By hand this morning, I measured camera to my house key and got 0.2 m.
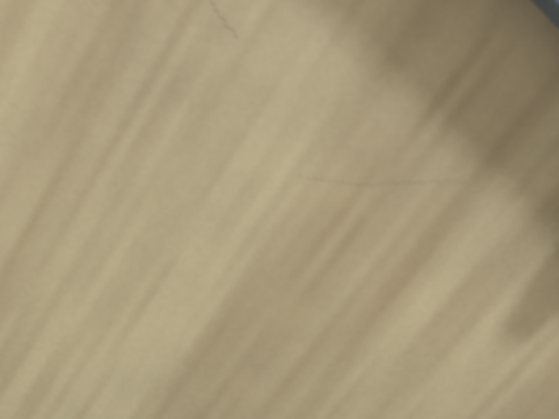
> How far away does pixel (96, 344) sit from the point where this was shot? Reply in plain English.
Roughly 0.118 m.
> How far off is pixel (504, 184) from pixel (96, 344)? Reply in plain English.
Straight line: 0.07 m.
